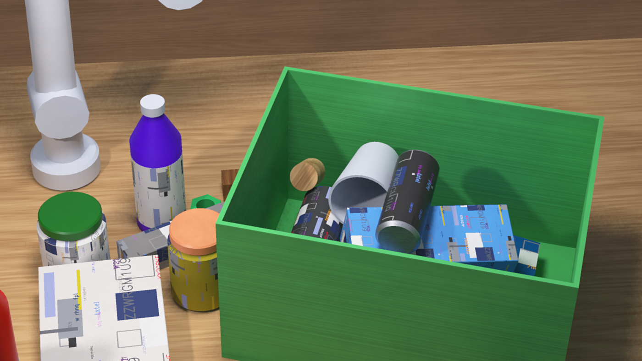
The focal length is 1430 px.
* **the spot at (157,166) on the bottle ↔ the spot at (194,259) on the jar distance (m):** 0.15
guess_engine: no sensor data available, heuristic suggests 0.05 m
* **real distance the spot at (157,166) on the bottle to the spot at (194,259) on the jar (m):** 0.15
